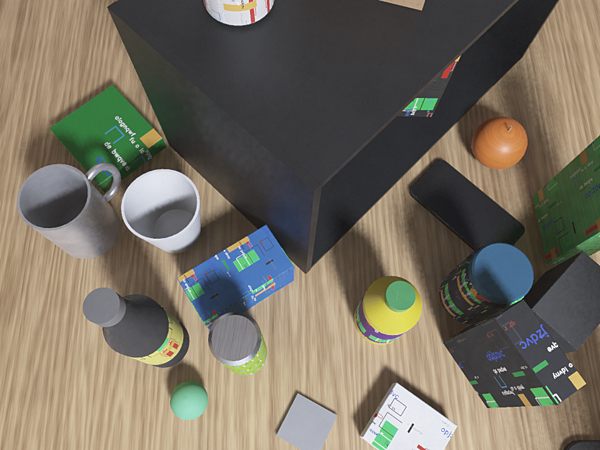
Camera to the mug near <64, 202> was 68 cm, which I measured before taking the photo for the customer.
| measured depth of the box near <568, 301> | 57.6 cm |
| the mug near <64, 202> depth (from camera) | 68 cm |
